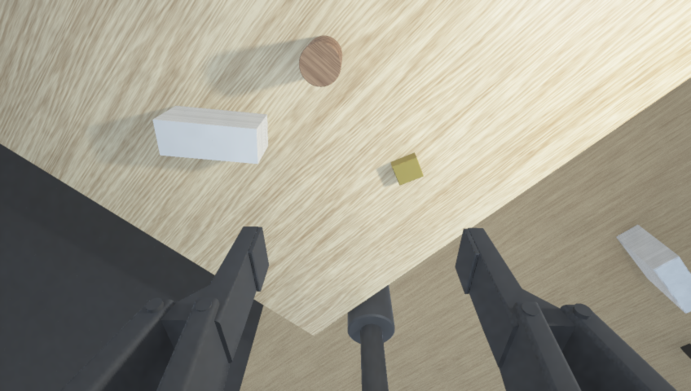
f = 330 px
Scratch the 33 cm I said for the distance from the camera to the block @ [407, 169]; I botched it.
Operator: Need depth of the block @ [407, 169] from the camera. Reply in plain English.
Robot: I'd say 44.9 cm.
